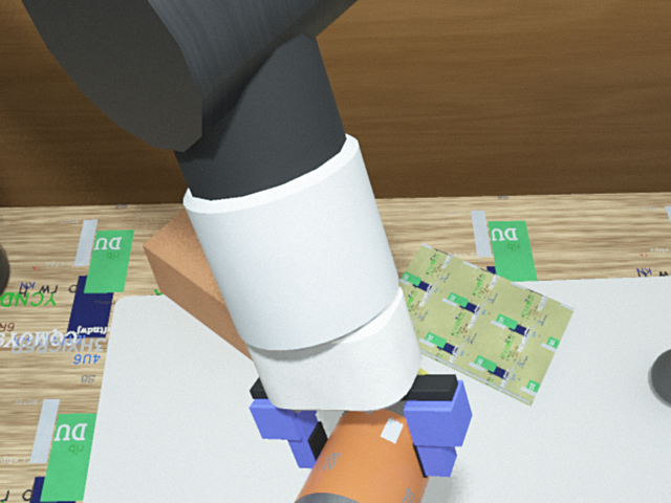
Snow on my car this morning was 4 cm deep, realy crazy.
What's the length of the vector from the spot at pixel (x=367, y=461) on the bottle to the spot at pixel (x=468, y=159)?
approximately 82.7 cm
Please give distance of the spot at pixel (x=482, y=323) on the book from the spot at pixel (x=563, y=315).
approximately 8.3 cm
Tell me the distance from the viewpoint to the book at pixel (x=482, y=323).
approximately 76.6 cm
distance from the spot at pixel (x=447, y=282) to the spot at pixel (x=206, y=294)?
approximately 25.5 cm
